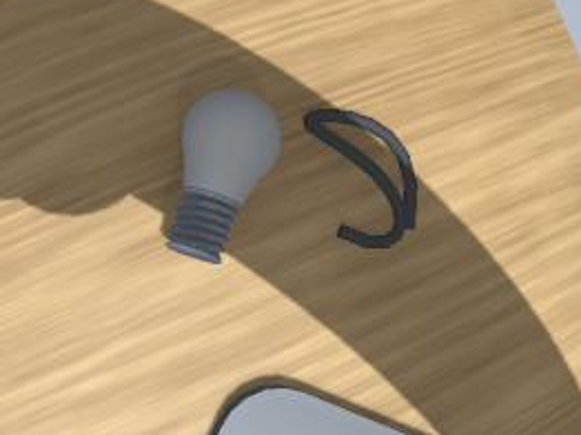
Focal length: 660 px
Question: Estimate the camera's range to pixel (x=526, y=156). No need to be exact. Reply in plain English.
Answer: I'd say 35 centimetres.

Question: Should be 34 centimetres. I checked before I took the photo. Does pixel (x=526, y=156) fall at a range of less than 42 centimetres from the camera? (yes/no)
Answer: Yes

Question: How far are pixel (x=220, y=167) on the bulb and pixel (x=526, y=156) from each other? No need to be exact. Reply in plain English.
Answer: It comes to 18 centimetres.

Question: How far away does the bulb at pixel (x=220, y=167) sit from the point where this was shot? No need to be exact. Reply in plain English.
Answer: The camera is 26 centimetres from the bulb at pixel (x=220, y=167).

